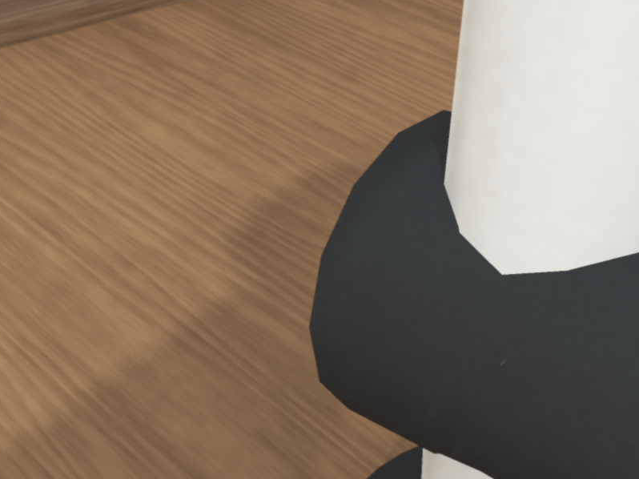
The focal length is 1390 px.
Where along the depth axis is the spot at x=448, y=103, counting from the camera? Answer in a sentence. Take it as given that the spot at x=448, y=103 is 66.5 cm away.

The camera depth at the spot at x=448, y=103 is 66.5 cm.

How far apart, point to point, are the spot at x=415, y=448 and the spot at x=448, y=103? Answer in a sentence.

In the real scene, the spot at x=415, y=448 and the spot at x=448, y=103 are separated by 30.3 cm, point to point.

